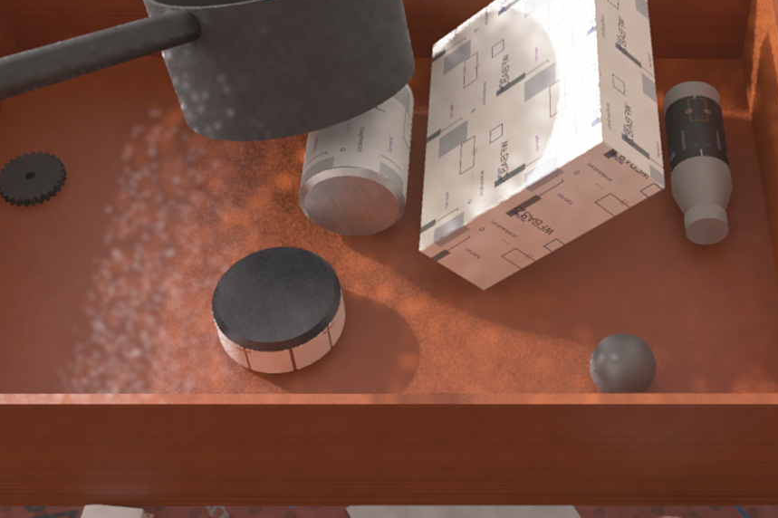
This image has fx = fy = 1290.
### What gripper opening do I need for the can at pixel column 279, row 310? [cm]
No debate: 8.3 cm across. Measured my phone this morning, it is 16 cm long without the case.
In reality, the can at pixel column 279, row 310 is 8.3 cm wide.

